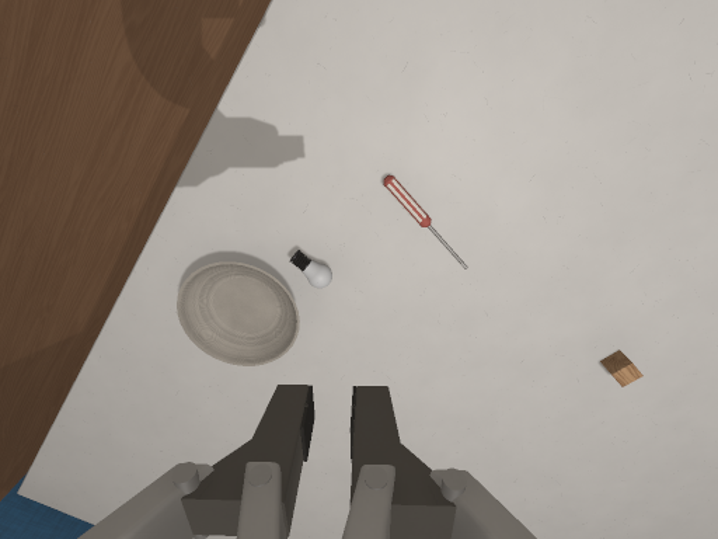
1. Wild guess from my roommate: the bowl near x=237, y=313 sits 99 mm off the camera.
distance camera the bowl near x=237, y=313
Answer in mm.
about 425 mm
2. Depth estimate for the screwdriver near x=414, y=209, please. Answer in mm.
about 355 mm
